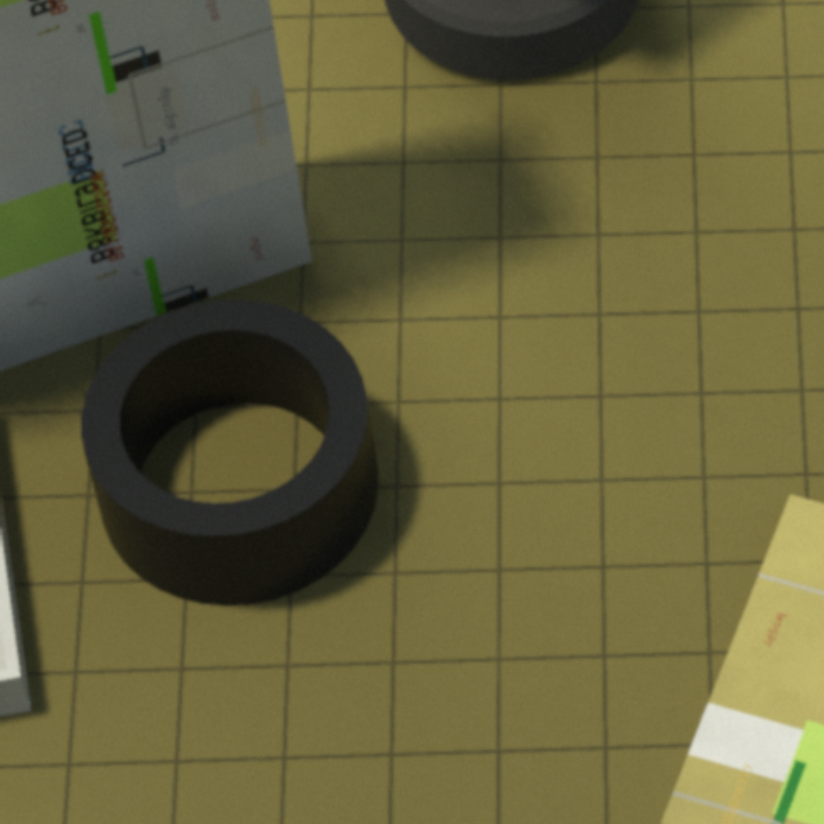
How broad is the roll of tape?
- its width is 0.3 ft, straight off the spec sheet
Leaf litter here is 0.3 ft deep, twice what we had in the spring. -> The roll of tape has a width of 0.3 ft.
